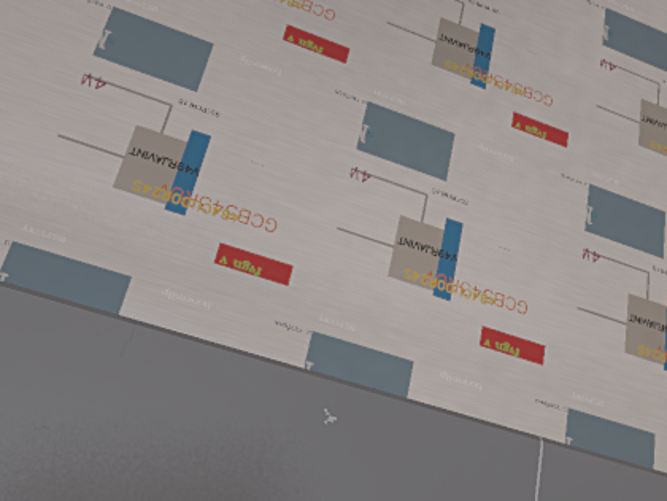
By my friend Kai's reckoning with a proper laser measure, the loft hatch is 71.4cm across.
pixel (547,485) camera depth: 26.1cm
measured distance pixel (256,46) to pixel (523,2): 36.4cm
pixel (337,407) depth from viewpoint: 25.4cm
